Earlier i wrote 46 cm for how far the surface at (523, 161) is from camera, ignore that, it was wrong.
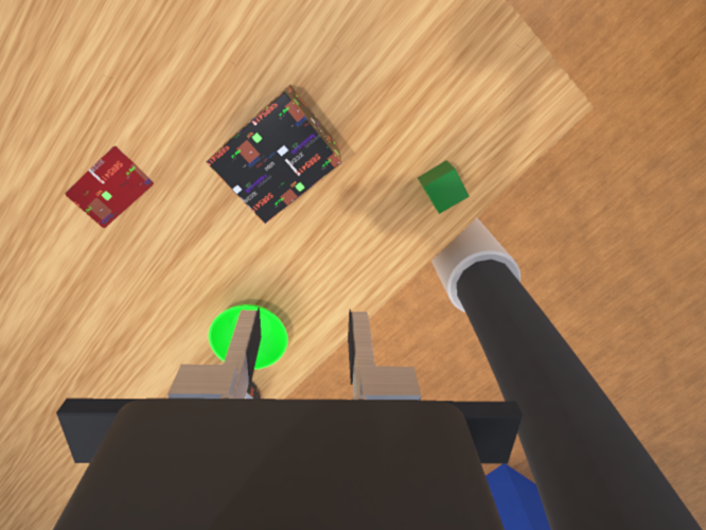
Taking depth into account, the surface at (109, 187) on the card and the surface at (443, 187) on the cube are 36 cm apart.
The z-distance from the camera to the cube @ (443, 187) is 46 cm.
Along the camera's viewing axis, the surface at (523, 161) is 49 cm out.
